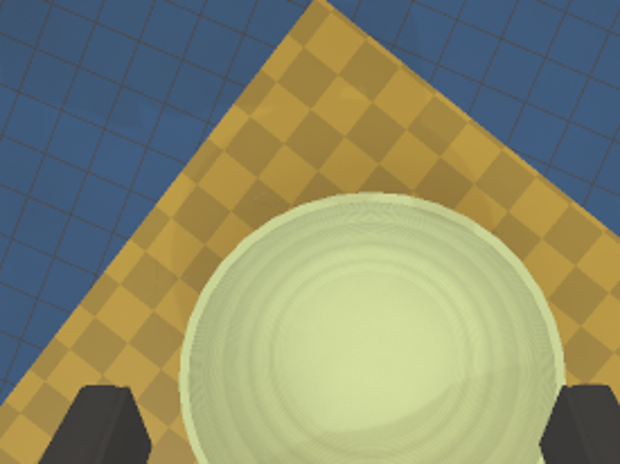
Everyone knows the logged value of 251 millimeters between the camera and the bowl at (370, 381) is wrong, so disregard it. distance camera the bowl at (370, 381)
211 millimeters.
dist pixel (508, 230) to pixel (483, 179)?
22 millimeters.
